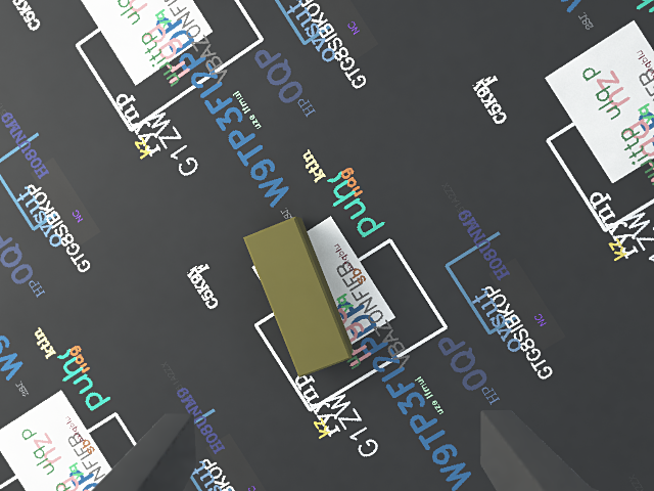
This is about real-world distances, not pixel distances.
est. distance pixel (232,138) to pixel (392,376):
188 mm.
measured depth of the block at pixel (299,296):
237 mm.
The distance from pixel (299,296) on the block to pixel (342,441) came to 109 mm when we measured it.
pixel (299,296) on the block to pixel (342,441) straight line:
109 mm.
